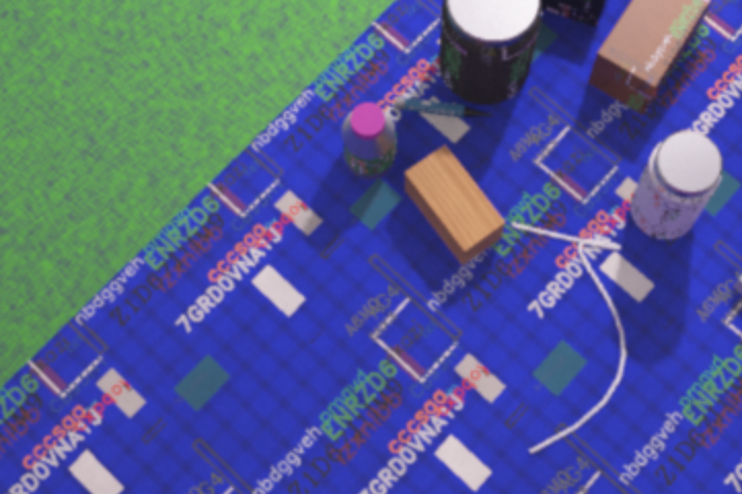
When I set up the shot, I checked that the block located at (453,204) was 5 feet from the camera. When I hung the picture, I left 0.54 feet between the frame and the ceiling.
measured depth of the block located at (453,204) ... 5 feet
